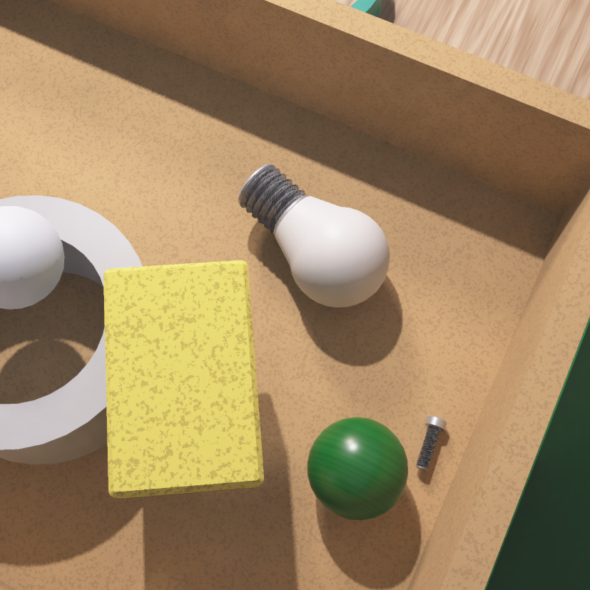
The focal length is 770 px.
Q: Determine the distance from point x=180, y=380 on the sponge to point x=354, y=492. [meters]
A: 0.085
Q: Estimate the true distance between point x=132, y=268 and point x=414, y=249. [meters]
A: 0.152
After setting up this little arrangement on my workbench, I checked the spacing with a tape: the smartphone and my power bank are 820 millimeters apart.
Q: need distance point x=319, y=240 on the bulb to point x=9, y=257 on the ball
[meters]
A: 0.129
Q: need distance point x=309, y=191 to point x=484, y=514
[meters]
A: 0.188
